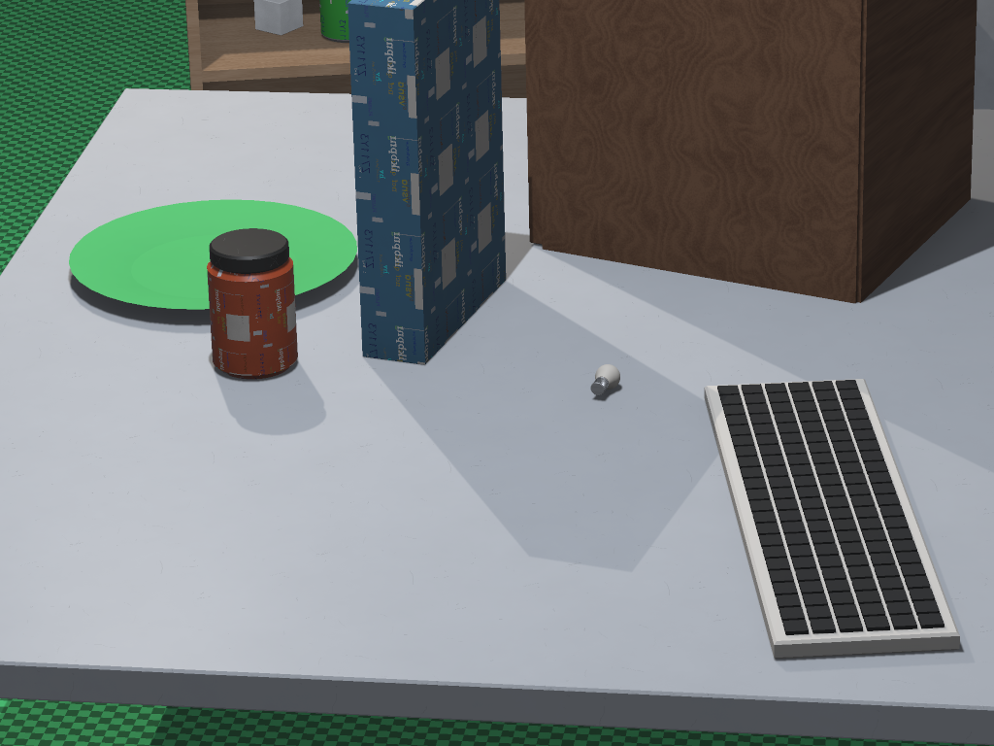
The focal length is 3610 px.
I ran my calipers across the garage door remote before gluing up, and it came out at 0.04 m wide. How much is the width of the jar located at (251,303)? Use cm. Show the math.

Distance from the camera ~ 294.7 cm
Opposite edges: (209, 305), (294, 301)
Span in pixels = sqrt((294 - 209)**2 + (305 - 301)**2) = 85 px
True span = distance from the camera * span in pixels / focal length = 294.7 * 85 / 3610 = 6.9 cm
